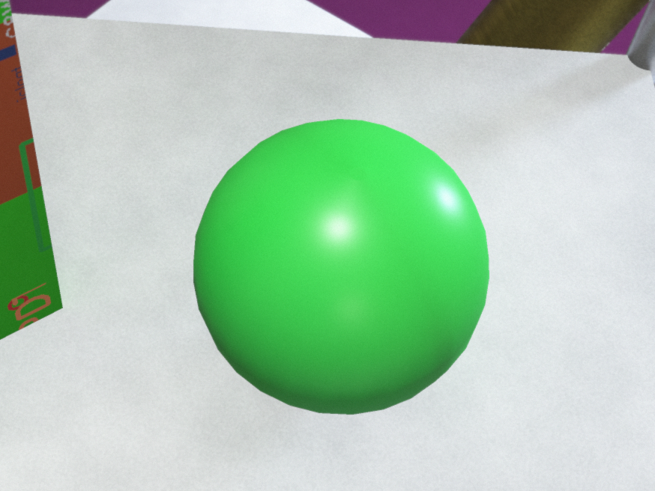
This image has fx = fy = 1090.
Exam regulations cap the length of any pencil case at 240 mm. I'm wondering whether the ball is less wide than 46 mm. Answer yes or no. No
